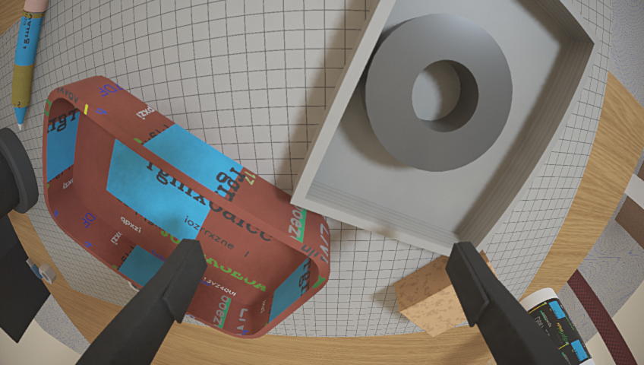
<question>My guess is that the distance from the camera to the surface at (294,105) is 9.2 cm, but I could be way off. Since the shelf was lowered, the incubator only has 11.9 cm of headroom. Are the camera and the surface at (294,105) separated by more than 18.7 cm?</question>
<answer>nope</answer>
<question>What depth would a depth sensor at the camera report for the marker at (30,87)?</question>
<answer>Somewhere near 11 cm.</answer>
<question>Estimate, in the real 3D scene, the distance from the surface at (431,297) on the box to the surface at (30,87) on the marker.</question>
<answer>Around 33.1 cm.</answer>
